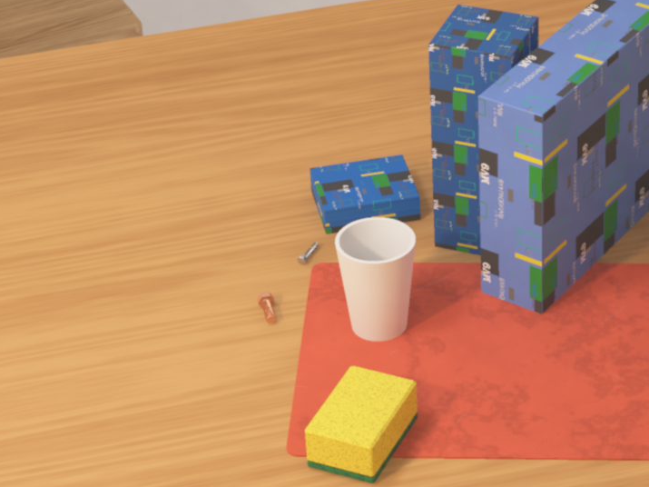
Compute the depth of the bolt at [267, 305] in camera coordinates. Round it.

2 m

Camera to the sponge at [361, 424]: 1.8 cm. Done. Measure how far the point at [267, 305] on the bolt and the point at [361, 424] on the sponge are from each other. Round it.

0.2 m

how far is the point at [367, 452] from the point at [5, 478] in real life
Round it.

0.3 m

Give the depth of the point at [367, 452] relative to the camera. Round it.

1.8 m

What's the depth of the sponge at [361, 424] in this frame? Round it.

1.8 cm can't be right. It looks like about 1.8 m.

